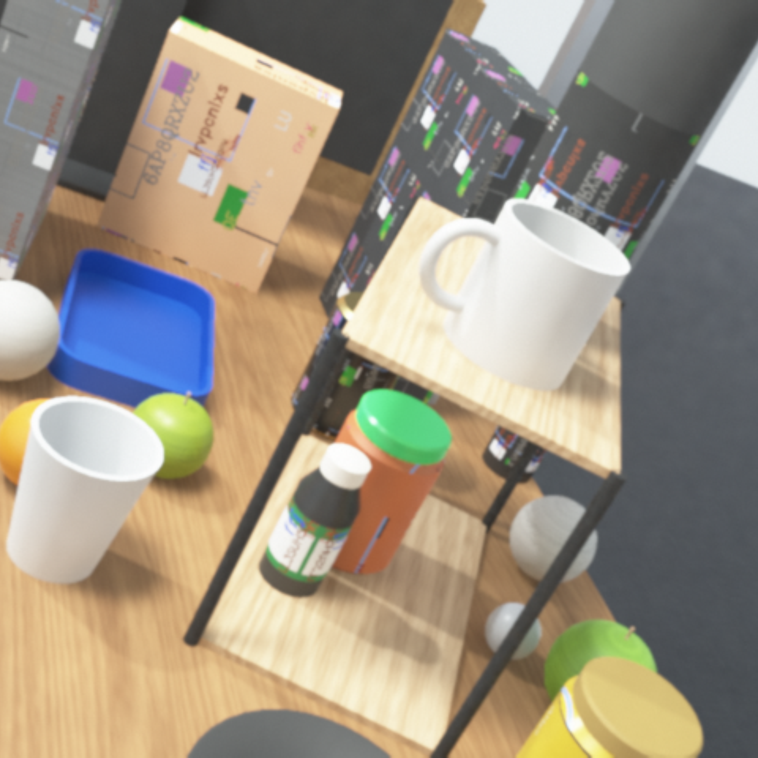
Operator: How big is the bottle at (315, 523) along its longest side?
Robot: close to 4.3 inches
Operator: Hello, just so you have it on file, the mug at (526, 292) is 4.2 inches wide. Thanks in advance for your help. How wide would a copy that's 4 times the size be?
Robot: That would be 16.8 inches.
